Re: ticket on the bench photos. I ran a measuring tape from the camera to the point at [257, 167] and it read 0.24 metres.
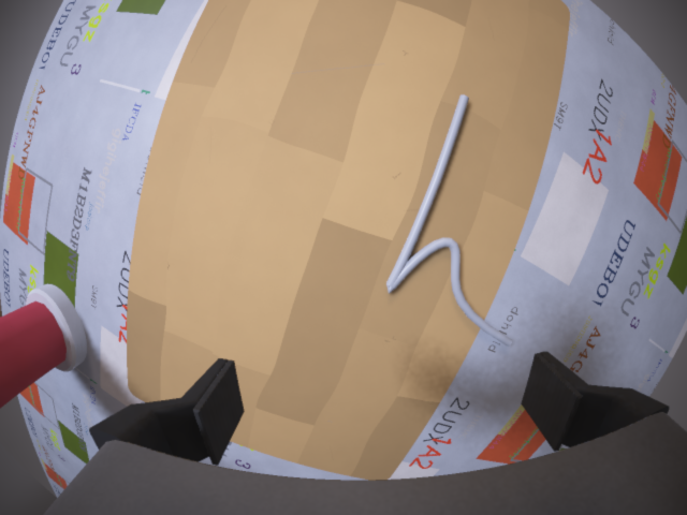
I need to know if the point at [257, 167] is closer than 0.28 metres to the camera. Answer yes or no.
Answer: yes
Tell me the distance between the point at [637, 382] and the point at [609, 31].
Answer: 0.46 metres
